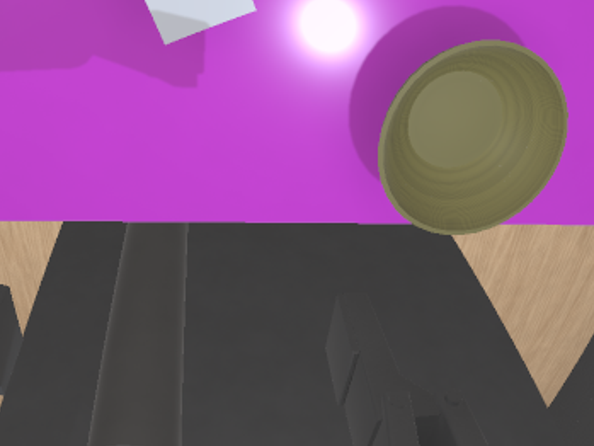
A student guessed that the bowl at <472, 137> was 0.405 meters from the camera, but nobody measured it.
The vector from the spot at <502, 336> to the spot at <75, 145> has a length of 0.712 meters.
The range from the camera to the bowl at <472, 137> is 0.32 meters.
